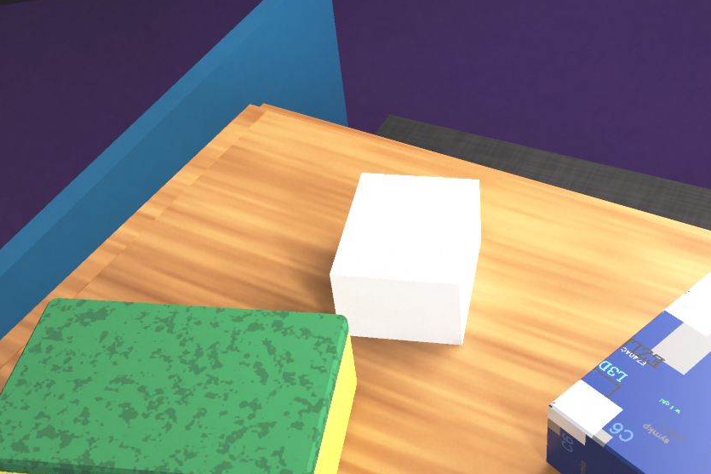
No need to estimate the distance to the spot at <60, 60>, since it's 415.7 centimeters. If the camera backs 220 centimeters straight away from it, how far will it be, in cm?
Going by the figure you gave, it's 635.7 centimeters.
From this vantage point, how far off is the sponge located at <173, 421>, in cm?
42.5 centimeters.
